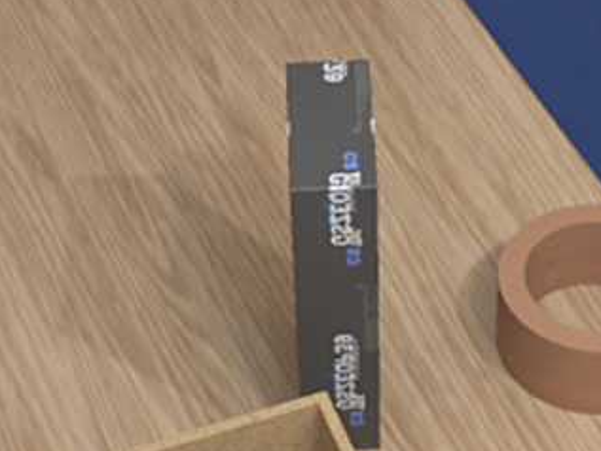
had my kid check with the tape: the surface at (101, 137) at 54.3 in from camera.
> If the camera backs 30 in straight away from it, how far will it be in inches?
84.3
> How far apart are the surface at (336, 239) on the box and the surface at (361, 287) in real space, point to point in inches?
1.5
